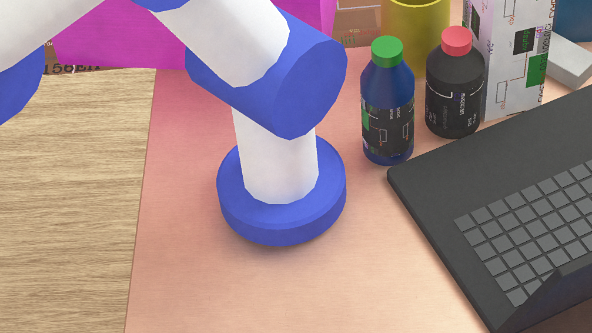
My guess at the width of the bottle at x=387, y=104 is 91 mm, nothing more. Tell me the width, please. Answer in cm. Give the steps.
Distance ≈ 108.0 cm
Edges: (361, 100), (414, 100)
Span in pixels = 414 - 361 = 53 px
Focal length ≈ 1110 px
True span = distance · span in pixels / focal length = 108.0 · 53 / 1110 = 5.2 cm
